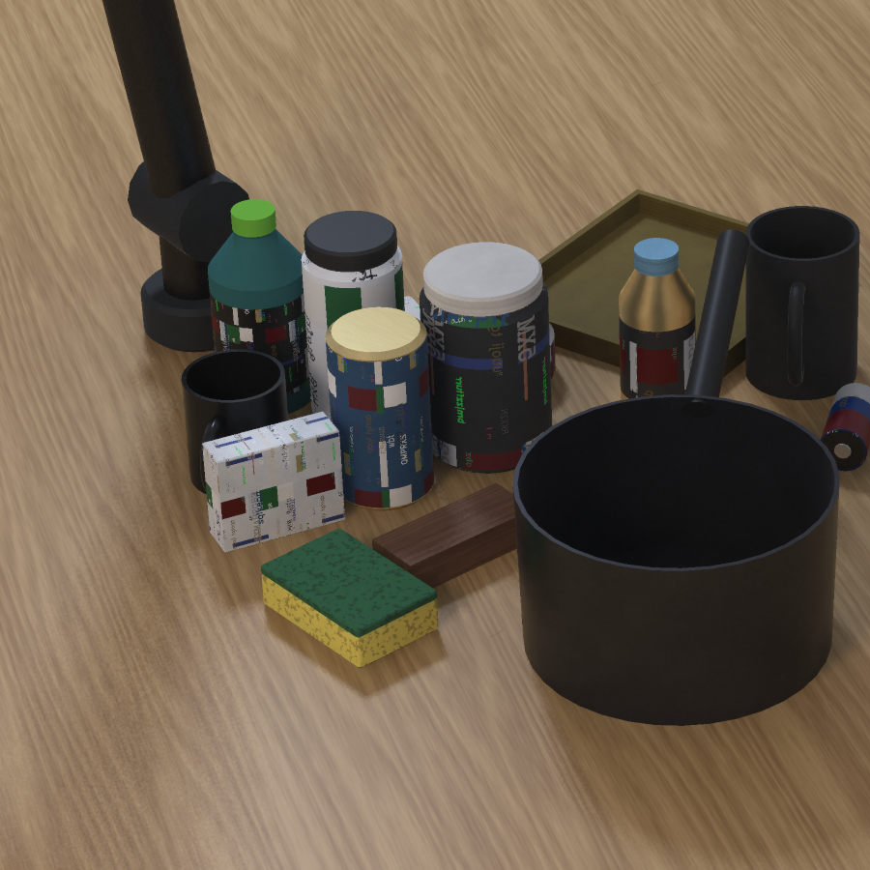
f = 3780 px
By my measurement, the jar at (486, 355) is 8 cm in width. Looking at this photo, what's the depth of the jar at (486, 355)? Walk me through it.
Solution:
True span = 8.0 cm (given)
Edge pixels: (429, 359), (549, 355)
Span in pixels = √((549 − 429)² + (359 − 355)²) = 120 px
Depth = focal length × true span / span in pixels = 3780 × 8.0 / 120 = 252.0 cm
